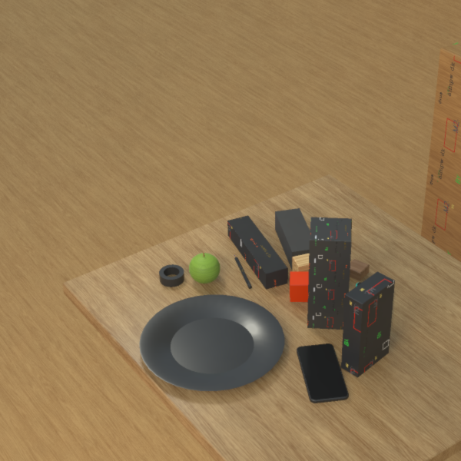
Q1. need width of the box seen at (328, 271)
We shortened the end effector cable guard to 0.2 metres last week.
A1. Around 0.07 metres

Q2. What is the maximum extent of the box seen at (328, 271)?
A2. Around 0.22 metres

